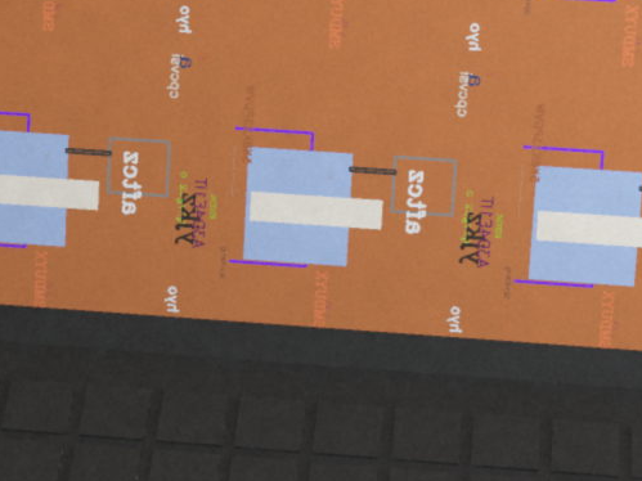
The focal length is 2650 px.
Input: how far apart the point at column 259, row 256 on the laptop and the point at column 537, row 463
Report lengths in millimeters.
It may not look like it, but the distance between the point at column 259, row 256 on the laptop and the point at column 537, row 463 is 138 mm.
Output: 138 mm.
